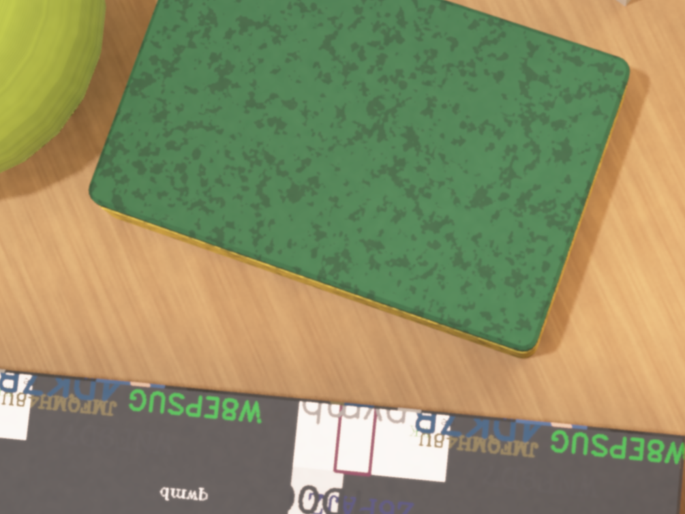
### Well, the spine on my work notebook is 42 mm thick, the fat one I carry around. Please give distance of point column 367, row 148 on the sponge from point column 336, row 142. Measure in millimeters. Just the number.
8

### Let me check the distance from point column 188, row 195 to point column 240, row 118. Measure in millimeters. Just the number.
22

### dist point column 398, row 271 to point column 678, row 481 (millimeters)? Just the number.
80

